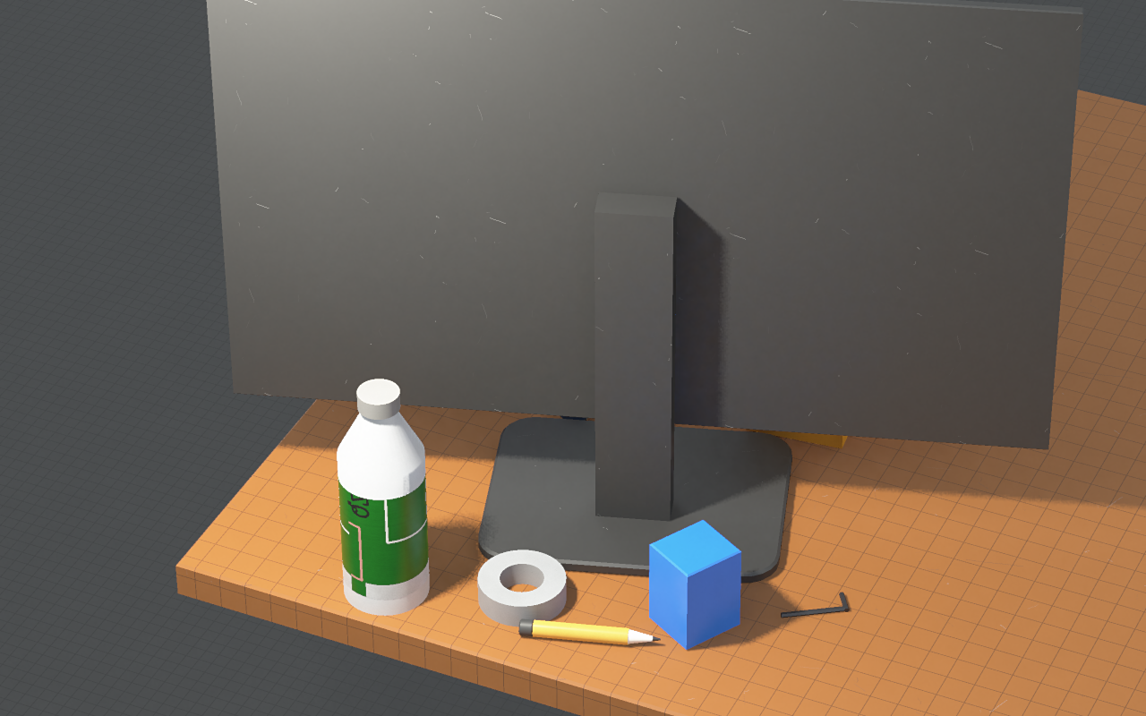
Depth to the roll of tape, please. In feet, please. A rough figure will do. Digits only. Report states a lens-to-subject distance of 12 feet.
12
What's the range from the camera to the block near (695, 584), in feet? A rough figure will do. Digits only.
12
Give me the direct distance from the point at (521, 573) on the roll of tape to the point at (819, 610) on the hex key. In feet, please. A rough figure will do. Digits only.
1
